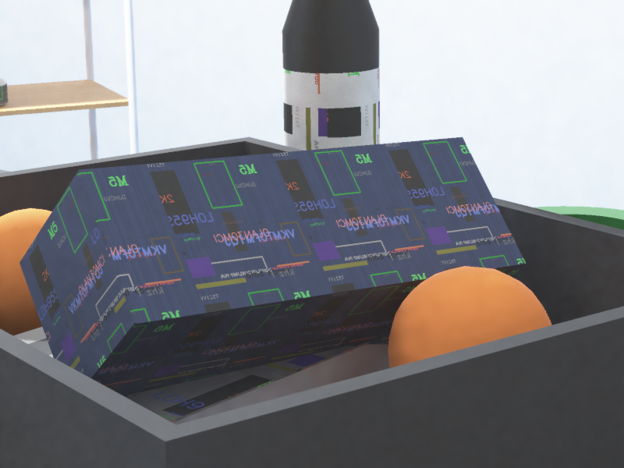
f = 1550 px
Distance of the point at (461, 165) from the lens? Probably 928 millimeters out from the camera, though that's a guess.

The camera is separated from the point at (461, 165) by 714 millimeters.

